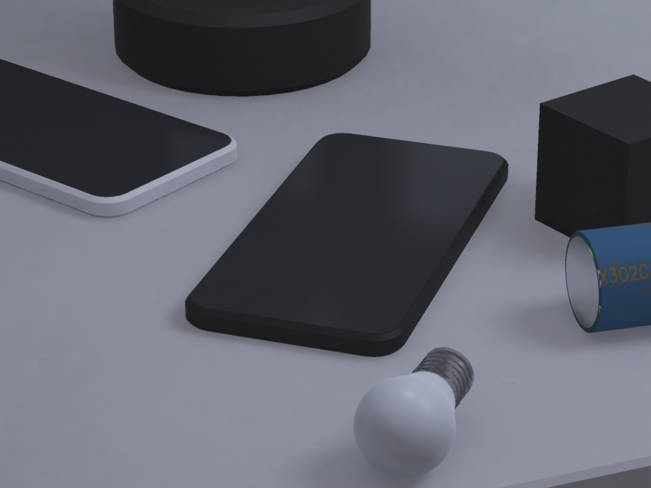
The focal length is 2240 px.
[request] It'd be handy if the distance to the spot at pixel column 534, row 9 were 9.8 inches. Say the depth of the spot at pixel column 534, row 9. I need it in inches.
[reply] 39.1
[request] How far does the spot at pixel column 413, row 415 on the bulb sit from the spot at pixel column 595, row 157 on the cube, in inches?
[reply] 6.7
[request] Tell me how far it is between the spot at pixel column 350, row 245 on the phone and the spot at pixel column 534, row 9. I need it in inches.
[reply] 10.6
